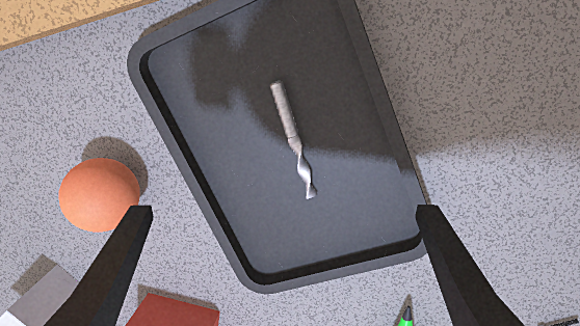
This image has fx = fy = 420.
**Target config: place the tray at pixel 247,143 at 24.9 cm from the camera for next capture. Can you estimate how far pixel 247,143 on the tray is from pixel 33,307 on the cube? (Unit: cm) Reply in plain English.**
Between pixel 33,307 on the cube and pixel 247,143 on the tray, the distance is 16.7 cm.

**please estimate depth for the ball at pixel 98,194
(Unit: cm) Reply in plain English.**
Seen from the camera, the ball at pixel 98,194 lies at a depth of 20.7 cm.

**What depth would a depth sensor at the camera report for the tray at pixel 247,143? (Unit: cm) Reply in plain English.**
The tray at pixel 247,143 sits 21.8 cm from the camera.

